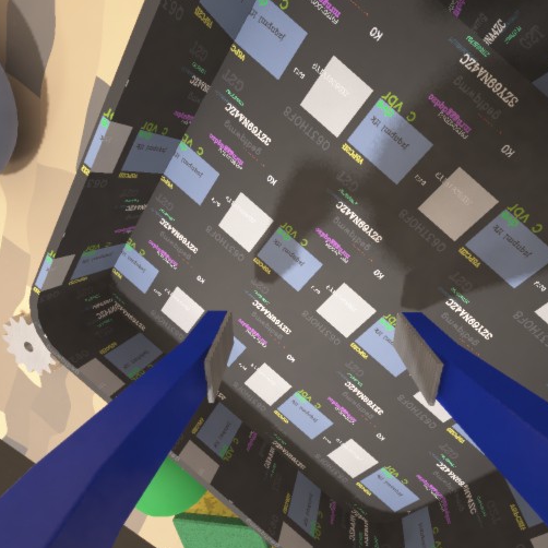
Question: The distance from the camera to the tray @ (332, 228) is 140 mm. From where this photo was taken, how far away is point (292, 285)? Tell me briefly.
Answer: Depth: 154 mm.

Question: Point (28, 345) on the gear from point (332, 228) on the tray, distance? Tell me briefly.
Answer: 241 mm

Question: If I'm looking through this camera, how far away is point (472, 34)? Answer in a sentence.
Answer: The depth is 107 mm.

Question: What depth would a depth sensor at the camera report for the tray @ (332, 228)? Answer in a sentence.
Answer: The camera is 140 mm from the tray @ (332, 228).

